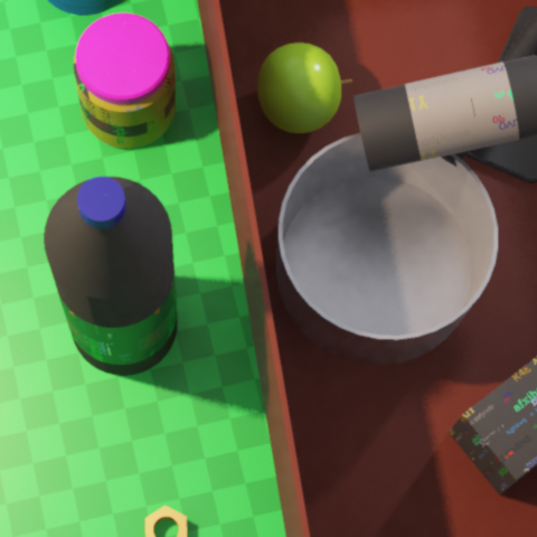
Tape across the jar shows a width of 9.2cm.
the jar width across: 9.2cm
